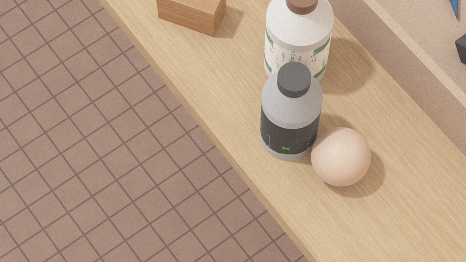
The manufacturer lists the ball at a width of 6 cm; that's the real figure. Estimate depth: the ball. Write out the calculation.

Physical size ≈ 6.0 cm (from the question)
Edges: (311, 156), (370, 156)
Size in pixels = 370 - 311 = 59 px
Focal length ≈ 1110 px
Depth = focal length × physical size / size in pixels = 1110 × 6.0 / 59 = 112.9 cm
